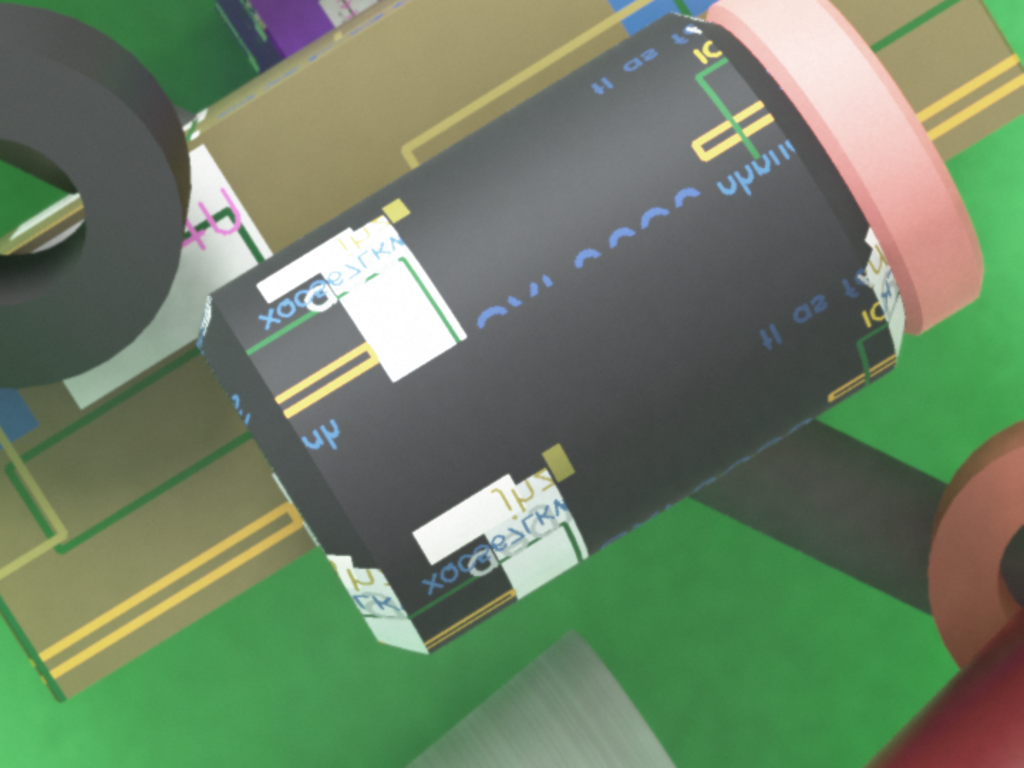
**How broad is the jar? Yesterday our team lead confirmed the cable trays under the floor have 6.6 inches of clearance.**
Somewhere near 2.7 inches.

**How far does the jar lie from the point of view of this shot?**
That's 21.8 inches.

